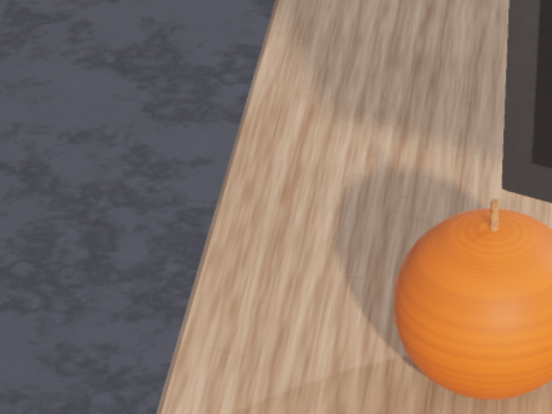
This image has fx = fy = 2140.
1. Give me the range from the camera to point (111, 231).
~2.113 m
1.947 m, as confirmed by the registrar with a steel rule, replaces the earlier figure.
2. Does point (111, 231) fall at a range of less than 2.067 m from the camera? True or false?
true
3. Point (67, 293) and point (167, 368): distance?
~0.142 m
